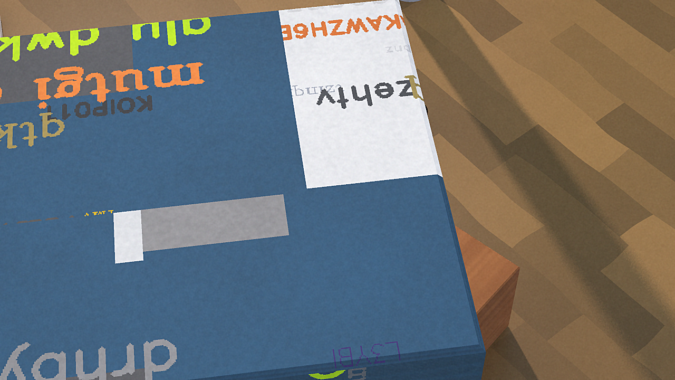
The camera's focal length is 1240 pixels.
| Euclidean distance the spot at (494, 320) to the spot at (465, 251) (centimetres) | 2 |
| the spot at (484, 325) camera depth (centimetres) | 31.5 |
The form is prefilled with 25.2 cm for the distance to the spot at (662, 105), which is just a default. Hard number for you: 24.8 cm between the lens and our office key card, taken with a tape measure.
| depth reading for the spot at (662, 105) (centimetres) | 38.5 |
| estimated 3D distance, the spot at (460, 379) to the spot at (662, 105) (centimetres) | 25 |
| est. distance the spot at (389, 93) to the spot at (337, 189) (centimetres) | 1.9 |
